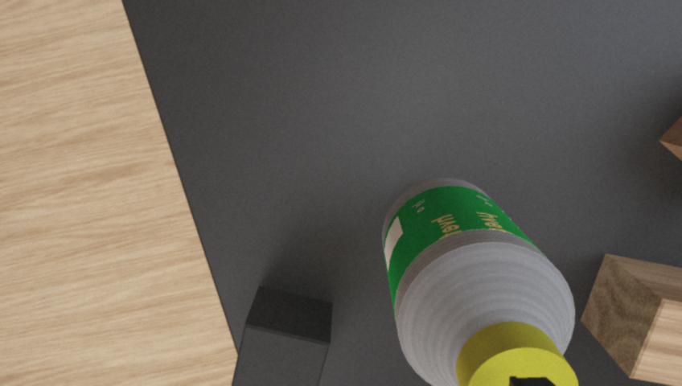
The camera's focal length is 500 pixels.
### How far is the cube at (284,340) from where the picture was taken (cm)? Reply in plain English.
Roughly 22.2 cm from the viewpoint.

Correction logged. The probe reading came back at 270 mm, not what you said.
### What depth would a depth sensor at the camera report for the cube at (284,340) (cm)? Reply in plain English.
27 cm, as you mentioned.

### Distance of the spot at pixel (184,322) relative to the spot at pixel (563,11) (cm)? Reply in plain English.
Straight line: 152 cm.

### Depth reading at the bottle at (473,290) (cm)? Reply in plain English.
18.4 cm from the camera.

